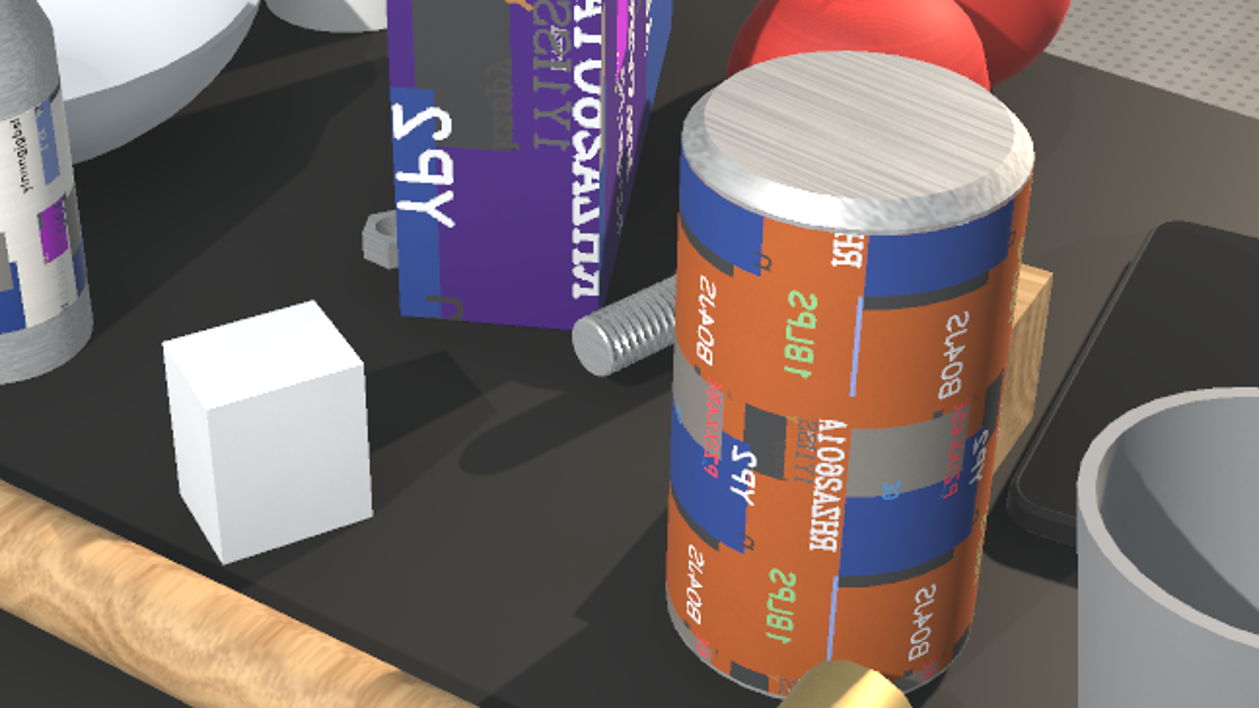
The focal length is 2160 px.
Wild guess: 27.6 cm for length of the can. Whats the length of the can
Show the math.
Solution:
Depth ≈ 43.0 cm
Edges: (840, 660), (861, 53)
Size in the image = √((861 − 840)² + (660 − 53)²) = 607 px
True size = depth × size in the image ÷ focal length = 43.0 × 607 ÷ 2160 = 12.1 cm
